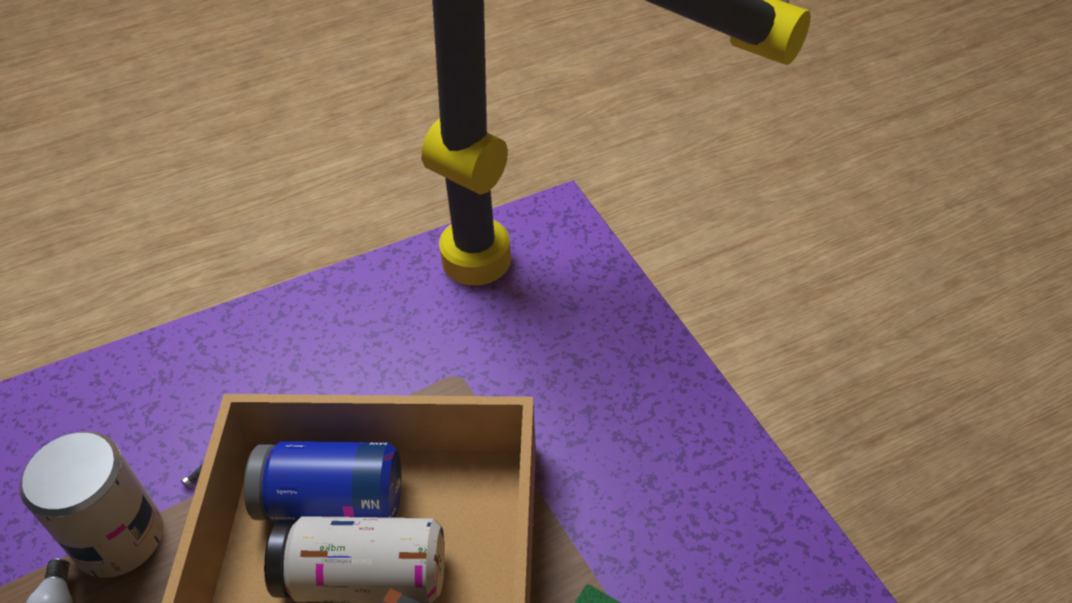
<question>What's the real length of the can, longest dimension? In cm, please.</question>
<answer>about 12.4 centimetres</answer>
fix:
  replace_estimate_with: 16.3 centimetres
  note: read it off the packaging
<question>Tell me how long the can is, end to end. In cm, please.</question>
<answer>16.3 centimetres</answer>
